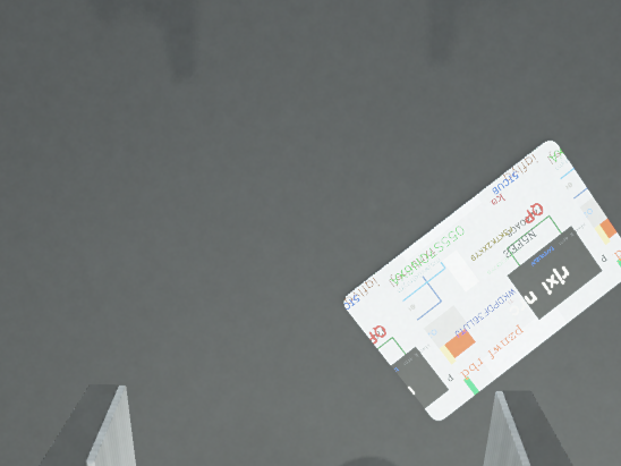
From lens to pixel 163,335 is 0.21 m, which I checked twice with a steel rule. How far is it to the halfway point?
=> 0.105 m
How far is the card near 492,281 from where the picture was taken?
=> Approx. 0.216 m
